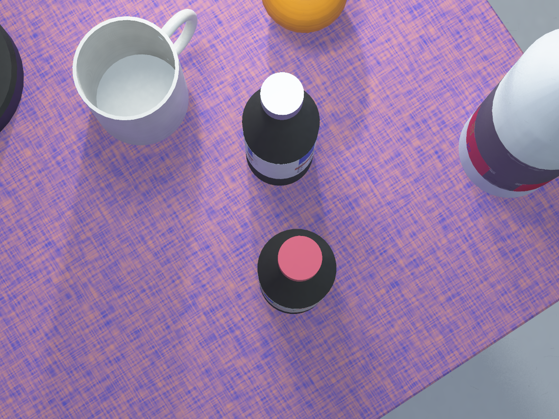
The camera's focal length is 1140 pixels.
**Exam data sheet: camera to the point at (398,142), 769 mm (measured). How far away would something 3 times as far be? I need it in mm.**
2307 mm

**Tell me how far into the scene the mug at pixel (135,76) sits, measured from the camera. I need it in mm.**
About 770 mm

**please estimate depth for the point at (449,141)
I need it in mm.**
About 769 mm

